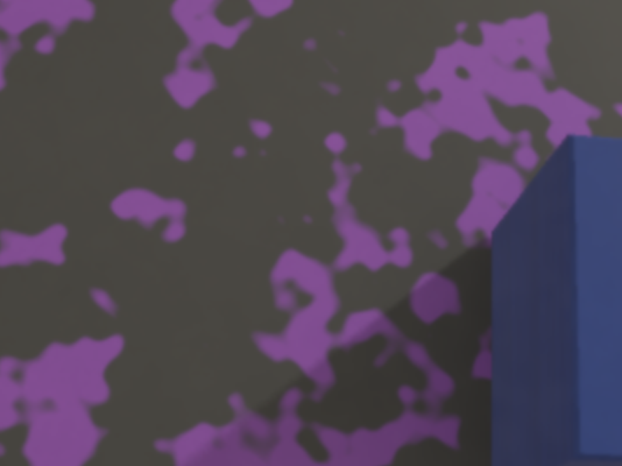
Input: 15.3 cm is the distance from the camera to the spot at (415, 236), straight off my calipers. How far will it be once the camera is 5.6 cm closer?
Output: It works out to 9.7 cm.
